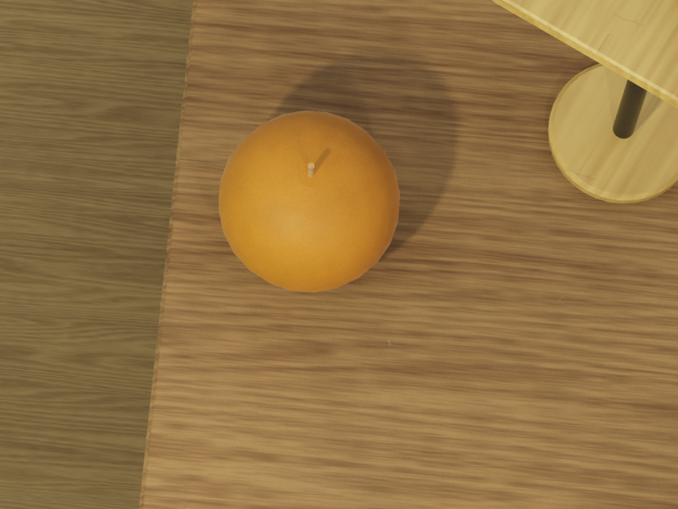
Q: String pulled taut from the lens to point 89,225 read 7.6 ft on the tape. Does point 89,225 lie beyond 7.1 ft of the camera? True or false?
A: true
